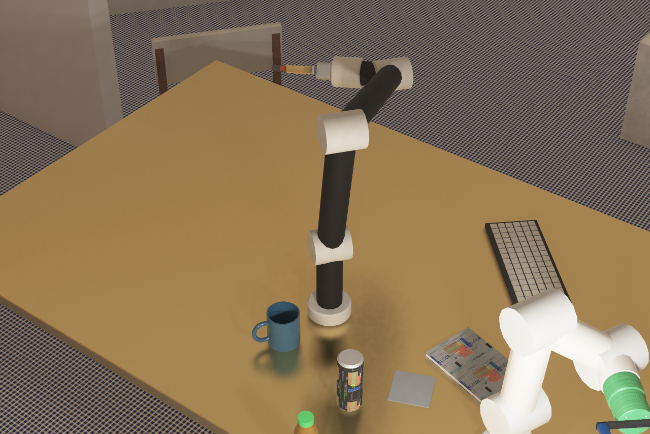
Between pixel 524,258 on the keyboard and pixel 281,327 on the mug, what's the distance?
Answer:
0.64 metres
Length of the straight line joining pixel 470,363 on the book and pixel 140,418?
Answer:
1.37 metres
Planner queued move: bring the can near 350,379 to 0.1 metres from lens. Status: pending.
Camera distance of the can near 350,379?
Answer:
2.15 metres
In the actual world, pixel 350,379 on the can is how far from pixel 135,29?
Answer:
3.44 metres
